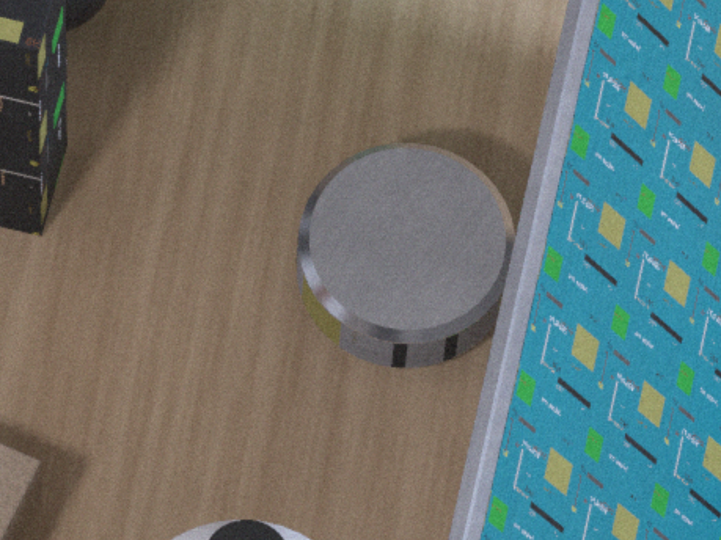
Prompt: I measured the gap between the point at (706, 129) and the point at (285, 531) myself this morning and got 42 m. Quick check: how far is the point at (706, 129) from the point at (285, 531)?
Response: I think there's been a mix-up: it looks like 0.3 m, not 42 m.

